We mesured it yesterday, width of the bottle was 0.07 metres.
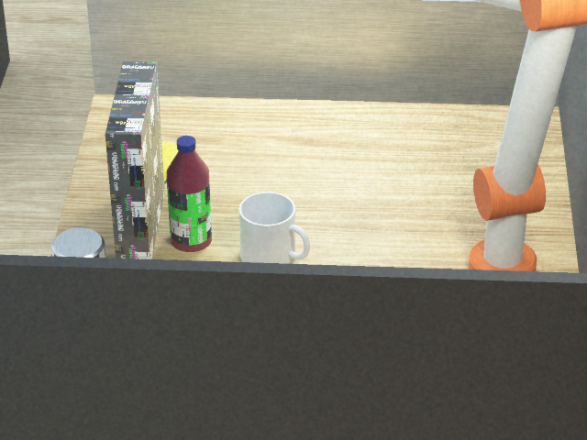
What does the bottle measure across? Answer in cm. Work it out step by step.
Physical span = 7.0 cm (your figure)
There's nothing to calculate: the width is 7.0 cm.
